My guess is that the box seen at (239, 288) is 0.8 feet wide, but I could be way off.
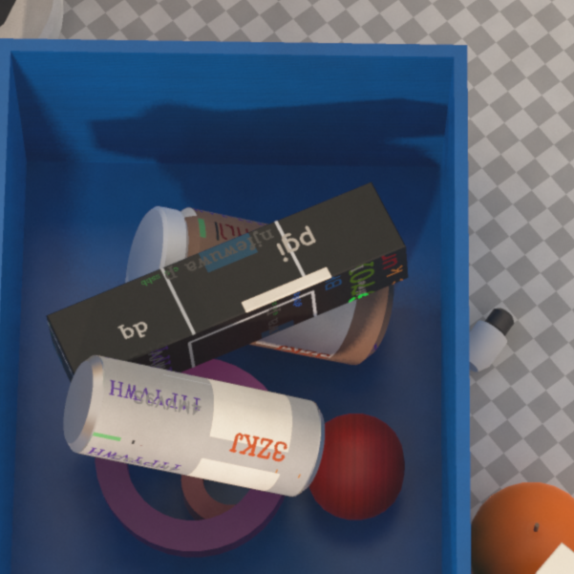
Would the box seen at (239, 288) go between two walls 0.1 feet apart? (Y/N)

N

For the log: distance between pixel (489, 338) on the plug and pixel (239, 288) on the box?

0.6 feet

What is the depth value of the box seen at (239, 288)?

7 feet

